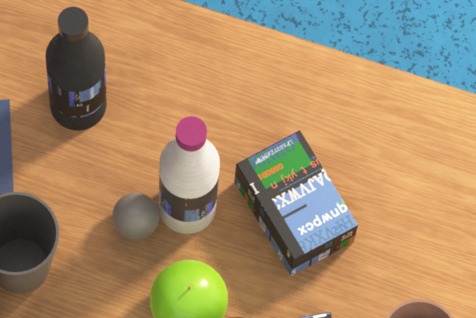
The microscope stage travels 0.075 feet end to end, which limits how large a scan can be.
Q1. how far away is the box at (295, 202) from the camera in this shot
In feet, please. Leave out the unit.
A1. 8.9

